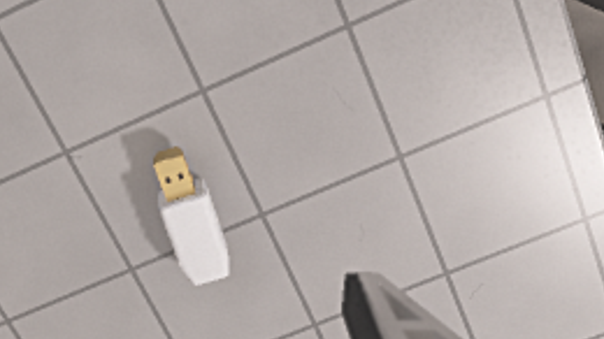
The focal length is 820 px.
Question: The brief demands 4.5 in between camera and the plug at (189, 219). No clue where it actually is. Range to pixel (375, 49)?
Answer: Estimated at 8.7 in.

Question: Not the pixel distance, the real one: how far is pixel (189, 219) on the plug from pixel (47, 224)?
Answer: Estimated: 1.7 in.

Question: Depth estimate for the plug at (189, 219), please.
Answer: About 8.6 in from the camera.

